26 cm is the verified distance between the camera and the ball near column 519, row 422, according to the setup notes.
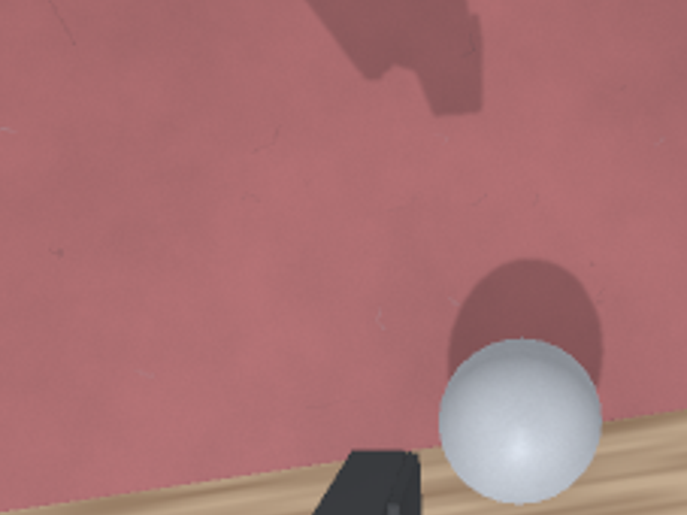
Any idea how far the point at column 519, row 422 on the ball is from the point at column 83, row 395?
12.6 cm
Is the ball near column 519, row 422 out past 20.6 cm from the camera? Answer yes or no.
Yes
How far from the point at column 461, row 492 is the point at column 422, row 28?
13.4 cm
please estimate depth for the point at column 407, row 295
31 cm
